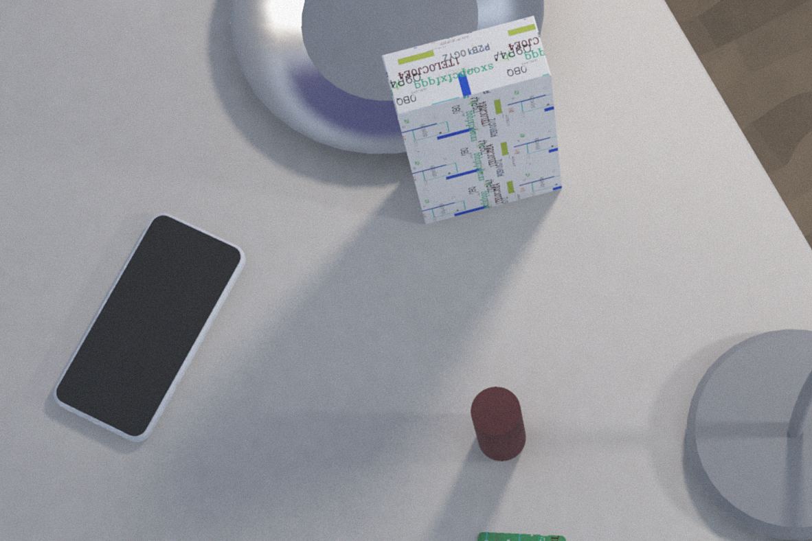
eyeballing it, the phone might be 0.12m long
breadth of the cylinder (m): 0.03
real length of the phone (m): 0.14
